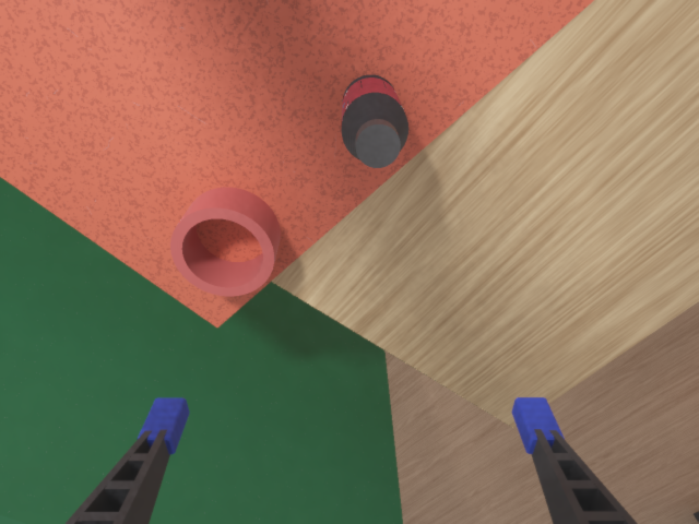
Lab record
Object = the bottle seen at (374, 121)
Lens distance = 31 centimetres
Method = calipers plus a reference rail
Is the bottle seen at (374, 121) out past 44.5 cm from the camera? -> No.
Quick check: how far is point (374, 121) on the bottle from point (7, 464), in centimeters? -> 48.7 cm.
